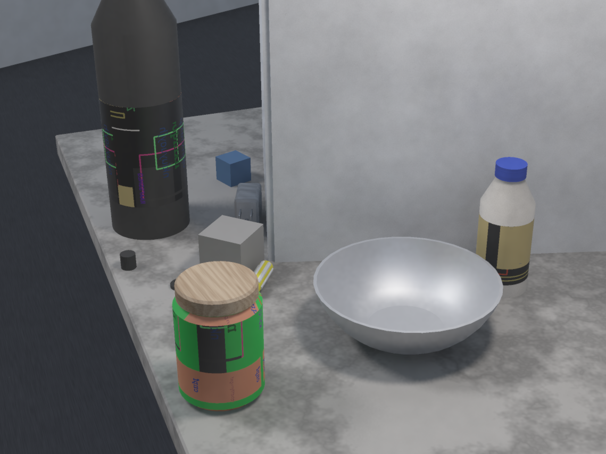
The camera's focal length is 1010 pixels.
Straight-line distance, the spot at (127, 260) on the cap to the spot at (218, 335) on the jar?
That's roughly 27.7 centimeters.
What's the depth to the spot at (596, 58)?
I'd estimate 98 centimeters.
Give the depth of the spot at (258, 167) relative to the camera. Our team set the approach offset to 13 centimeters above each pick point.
About 128.3 centimeters from the camera.
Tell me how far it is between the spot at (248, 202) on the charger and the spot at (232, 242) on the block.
It's about 12 centimeters.
